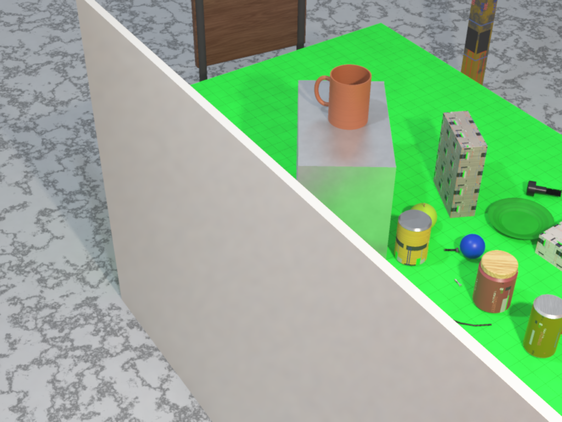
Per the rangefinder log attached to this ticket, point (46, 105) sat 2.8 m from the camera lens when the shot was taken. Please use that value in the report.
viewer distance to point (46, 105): 2.8 m.
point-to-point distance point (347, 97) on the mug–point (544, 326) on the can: 0.5 m.
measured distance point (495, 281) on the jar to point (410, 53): 0.8 m.
